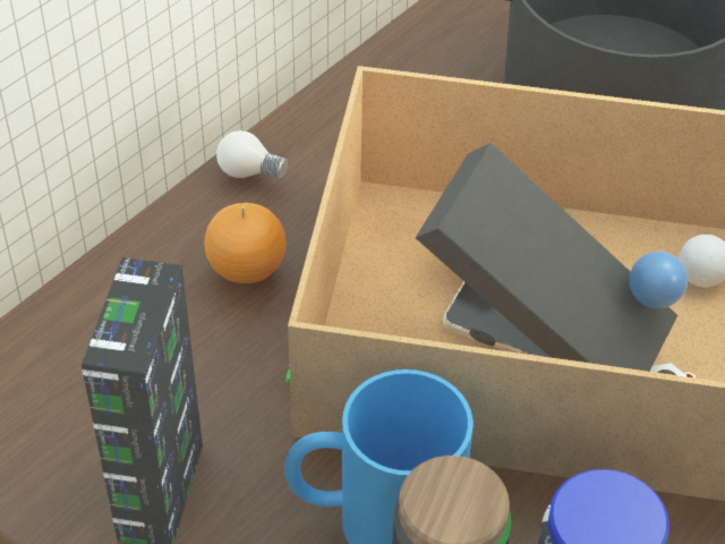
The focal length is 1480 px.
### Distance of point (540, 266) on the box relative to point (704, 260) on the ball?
About 165 mm apart.

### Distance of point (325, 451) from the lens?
I'd estimate 1025 mm.

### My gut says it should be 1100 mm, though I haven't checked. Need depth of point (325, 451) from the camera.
1025 mm from the camera.

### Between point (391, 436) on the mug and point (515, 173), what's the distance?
It comes to 198 mm.

